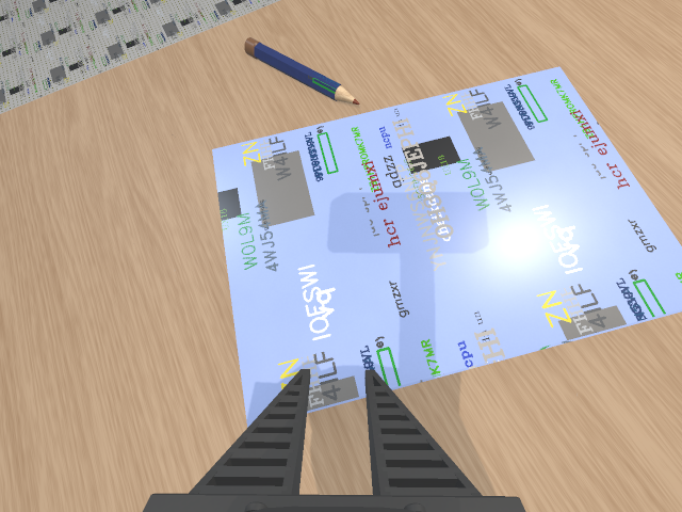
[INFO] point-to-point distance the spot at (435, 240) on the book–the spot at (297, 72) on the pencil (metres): 0.151
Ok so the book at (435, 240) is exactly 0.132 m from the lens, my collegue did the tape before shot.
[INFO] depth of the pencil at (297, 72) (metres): 0.191
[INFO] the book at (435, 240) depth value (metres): 0.132
